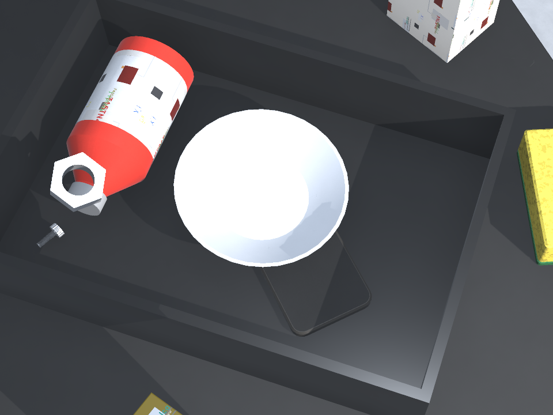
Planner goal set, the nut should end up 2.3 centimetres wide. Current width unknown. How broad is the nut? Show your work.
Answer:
Distance from the camera ≈ 76.0 cm
Opposite edges: (52, 178), (103, 186)
Size in pixels = √((103 − 52)² + (186 − 178)²) = 52 px
Focal length ≈ 990 px
Real size = distance from the camera × size in pixels / focal length = 76.0 × 52 / 990 = 4.0 cm
